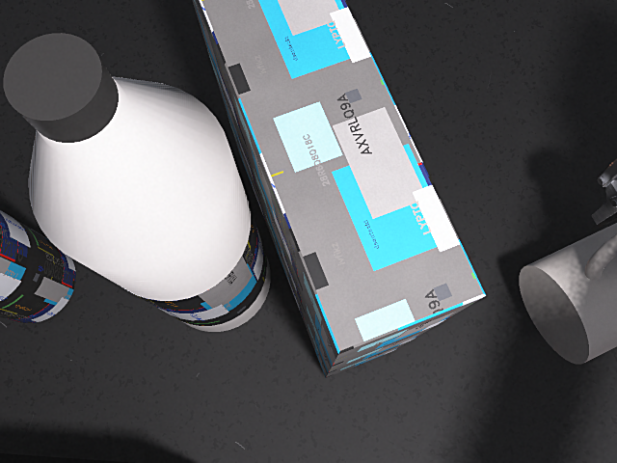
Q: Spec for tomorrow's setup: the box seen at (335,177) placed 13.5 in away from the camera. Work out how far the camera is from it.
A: Roughly 8.8 in
